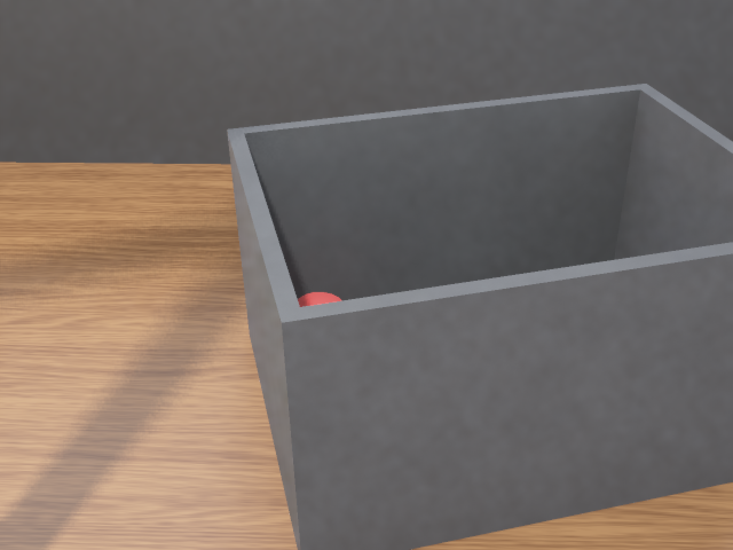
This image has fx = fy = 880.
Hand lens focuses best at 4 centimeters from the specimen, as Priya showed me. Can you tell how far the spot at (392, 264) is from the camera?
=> 86.4 centimeters
